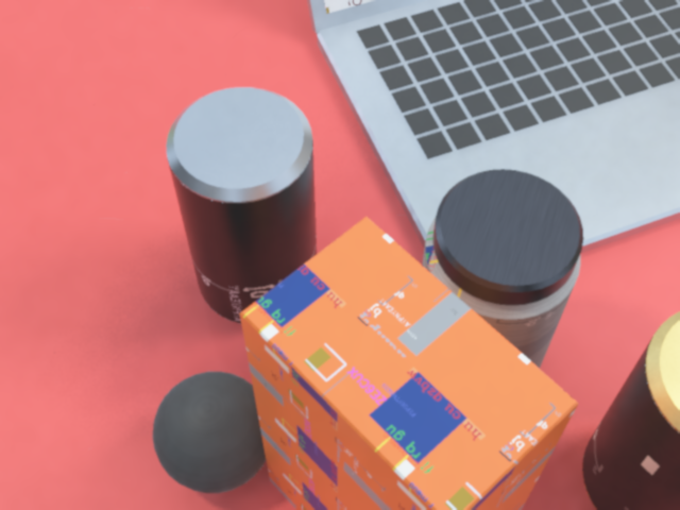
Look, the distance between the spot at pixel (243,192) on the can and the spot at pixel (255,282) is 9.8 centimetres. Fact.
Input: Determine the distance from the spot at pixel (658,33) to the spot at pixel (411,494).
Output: ~58.5 centimetres
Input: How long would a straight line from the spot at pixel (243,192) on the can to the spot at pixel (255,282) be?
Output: 9.8 centimetres
